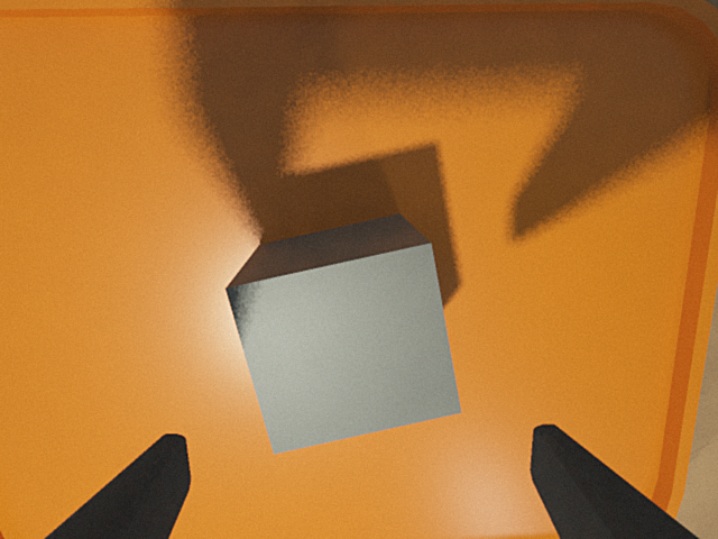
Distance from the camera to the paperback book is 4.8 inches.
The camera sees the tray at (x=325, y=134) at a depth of 7.2 inches.
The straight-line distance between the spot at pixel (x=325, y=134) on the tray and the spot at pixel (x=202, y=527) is 7.2 inches.
